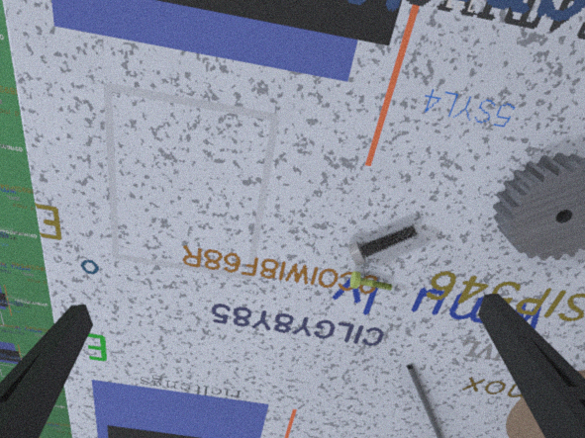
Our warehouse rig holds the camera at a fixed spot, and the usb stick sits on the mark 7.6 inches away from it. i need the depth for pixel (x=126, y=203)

About 8.2 inches.

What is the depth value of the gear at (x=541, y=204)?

About 7.3 inches.

